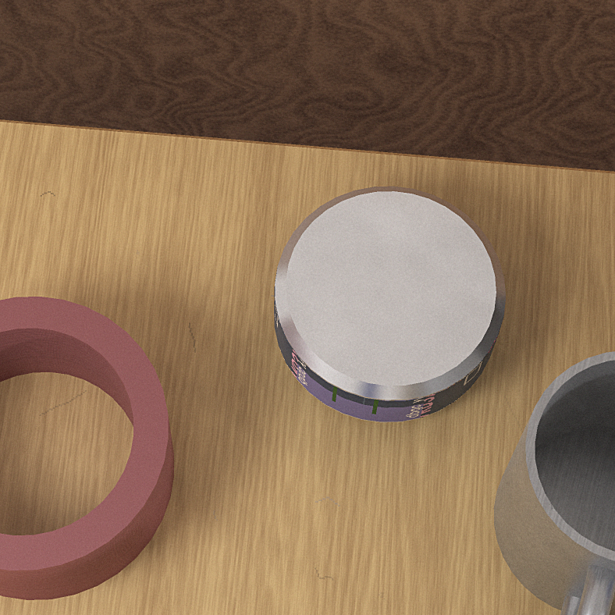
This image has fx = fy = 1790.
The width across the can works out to 84 mm.
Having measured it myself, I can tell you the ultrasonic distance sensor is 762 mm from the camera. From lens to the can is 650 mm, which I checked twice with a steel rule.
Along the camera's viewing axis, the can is 650 mm out.
